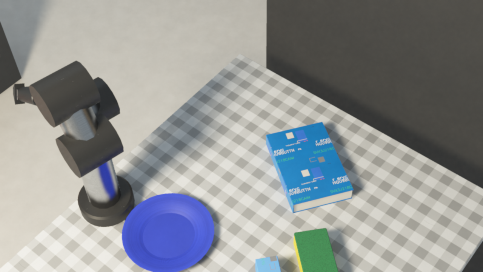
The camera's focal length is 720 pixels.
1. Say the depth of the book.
about 1.49m
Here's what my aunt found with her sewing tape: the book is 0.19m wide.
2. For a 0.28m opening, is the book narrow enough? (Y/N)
Y
